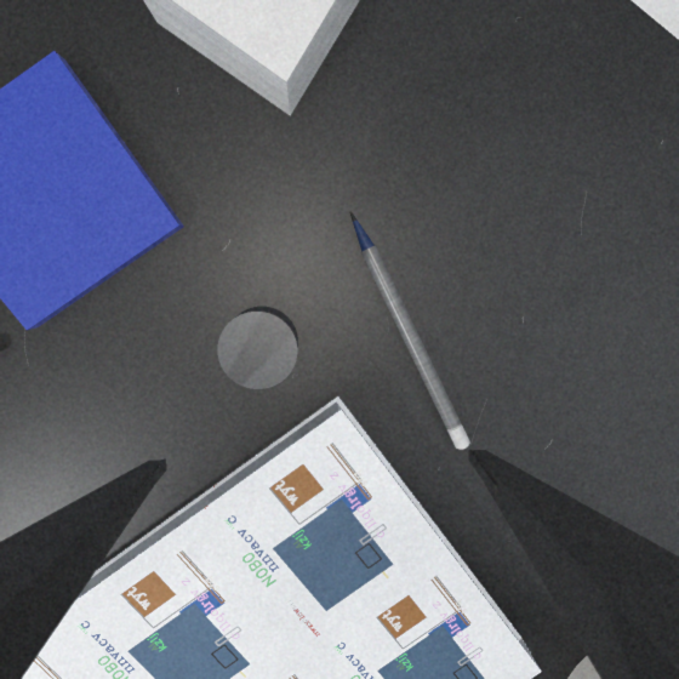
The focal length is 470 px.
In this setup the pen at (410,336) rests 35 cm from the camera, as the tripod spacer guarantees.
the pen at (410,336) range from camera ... 35 cm
